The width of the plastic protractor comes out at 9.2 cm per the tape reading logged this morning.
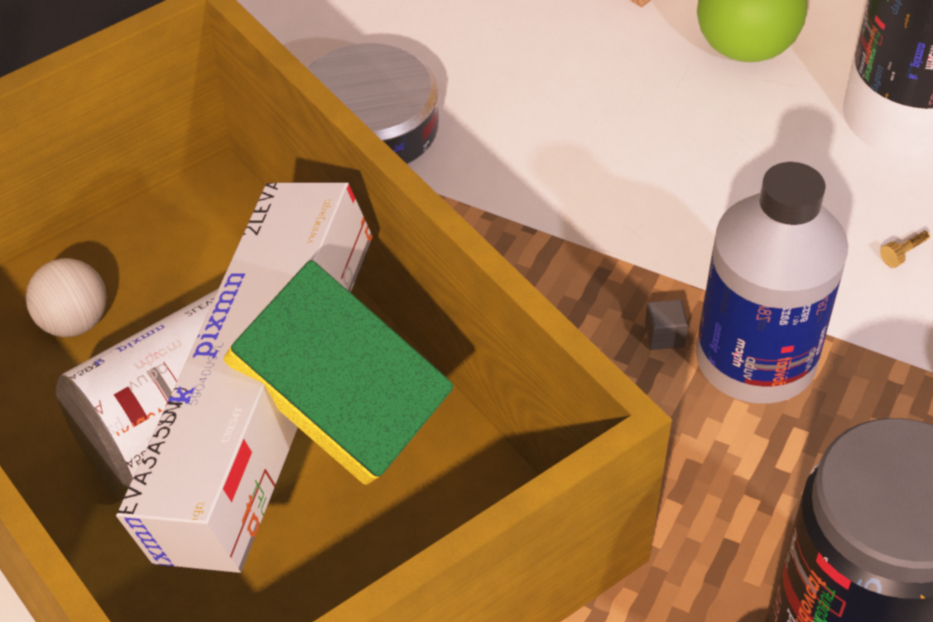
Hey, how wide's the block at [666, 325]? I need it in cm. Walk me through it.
Depth ≈ 89.1 cm
Endpoints: (646, 326), (686, 322)
Span in the image = √((686 − 646)² + (326 − 322)²) = 40 px
Focal length ≈ 1660 px
True span = depth × span in the image ÷ focal length = 89.1 × 40 ÷ 1660 = 2.1 cm
